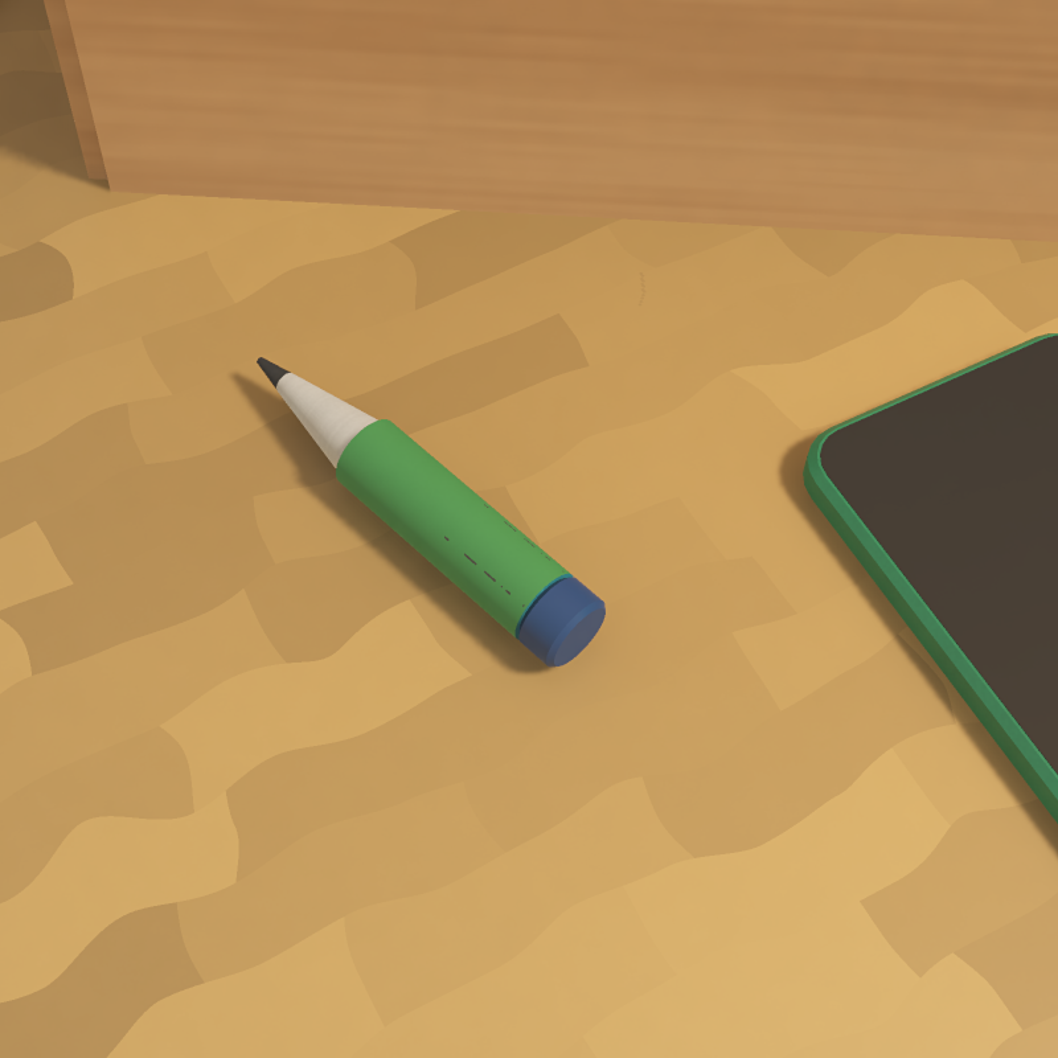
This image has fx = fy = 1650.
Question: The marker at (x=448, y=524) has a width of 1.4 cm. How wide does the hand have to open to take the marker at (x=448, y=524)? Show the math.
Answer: Actual size ≈ 1.4 cm (as stated)
No estimate is needed, so the answer is 1.4 cm.
